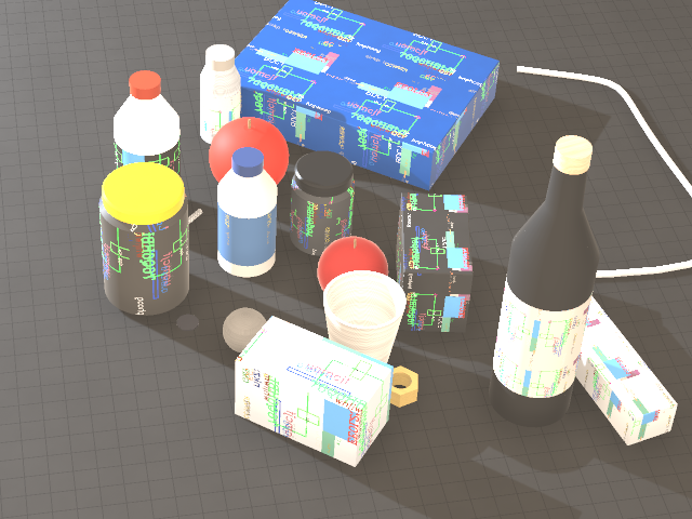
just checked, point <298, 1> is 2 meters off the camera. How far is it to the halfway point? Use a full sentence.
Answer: It works out to 1 meter.
